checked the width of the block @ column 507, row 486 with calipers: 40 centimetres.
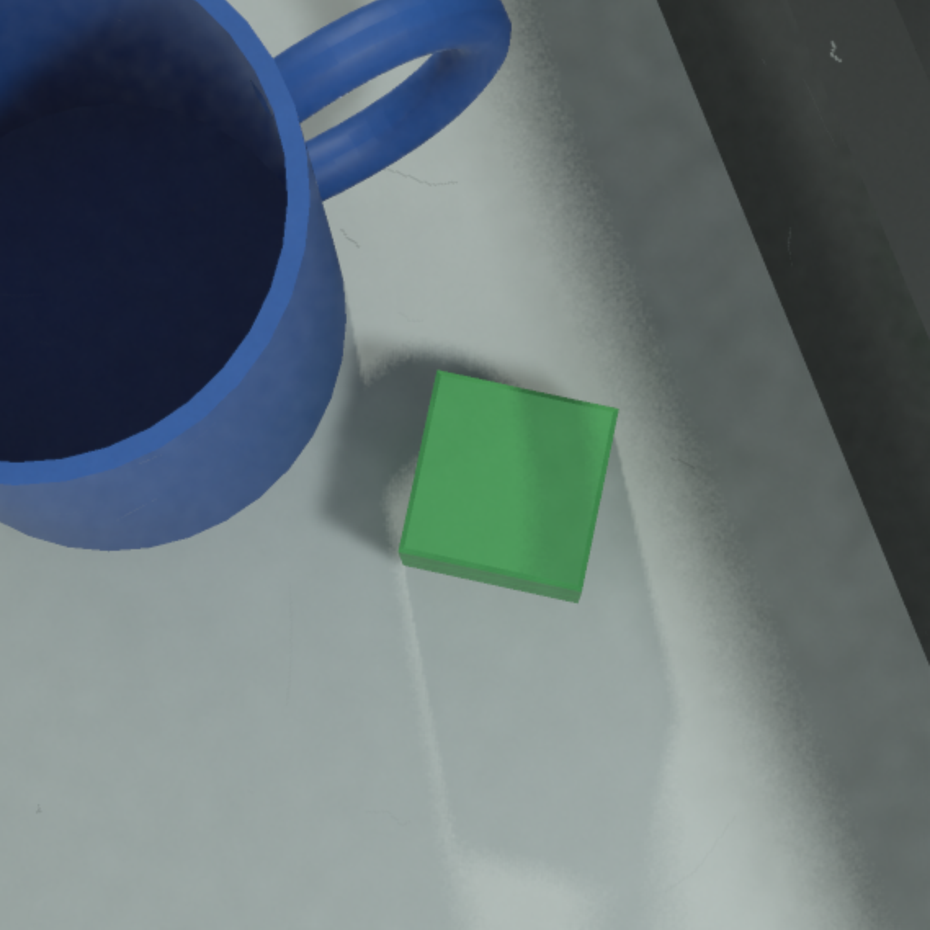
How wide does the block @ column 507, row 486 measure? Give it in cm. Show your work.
40 centimetres can't be right, so I'll go by the picture.
Depth ≈ 52.2 cm
Opposite edges: (417, 467), (598, 506)
Span in pixels = √((598 - 417)² + (506 - 467)²) = 185 px
Focal length ≈ 3350 px
Actual span = depth · span in pixels / focal length = 52.2 · 185 / 3350 = 2.9 cm
